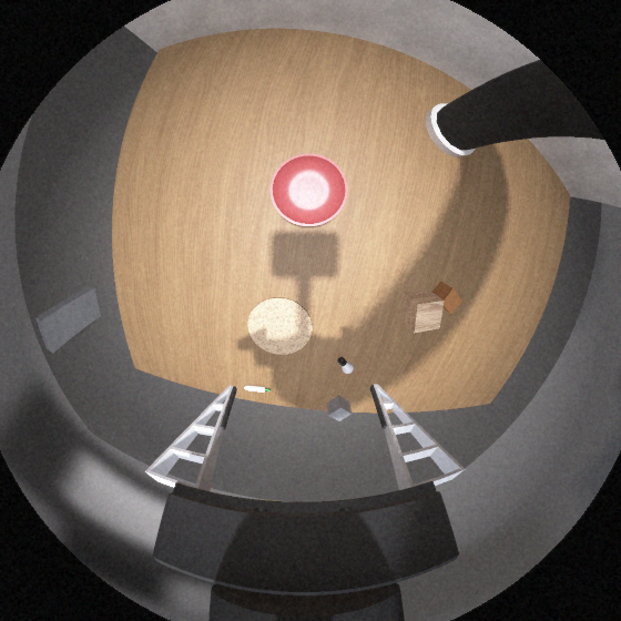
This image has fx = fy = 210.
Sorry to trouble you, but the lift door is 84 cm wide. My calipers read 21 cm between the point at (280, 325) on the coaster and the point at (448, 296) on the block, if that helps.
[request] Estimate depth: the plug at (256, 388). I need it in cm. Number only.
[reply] 29.8
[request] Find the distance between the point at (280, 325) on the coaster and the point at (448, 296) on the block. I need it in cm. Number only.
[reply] 21
